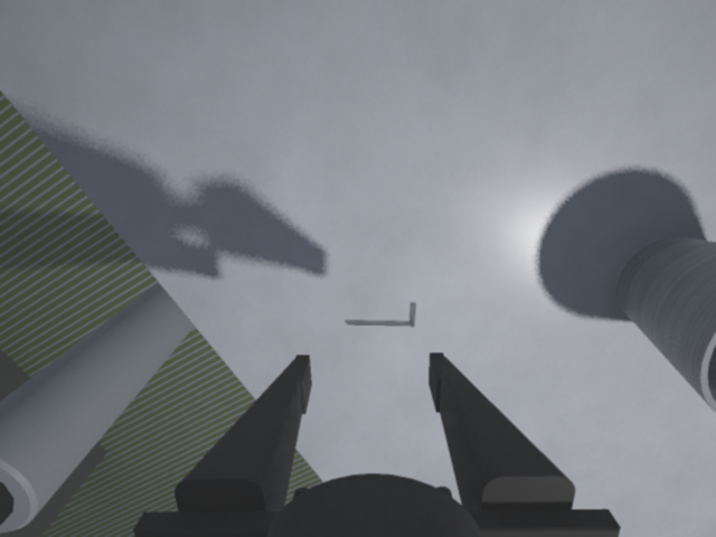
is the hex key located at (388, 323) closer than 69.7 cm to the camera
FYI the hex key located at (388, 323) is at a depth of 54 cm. Yep
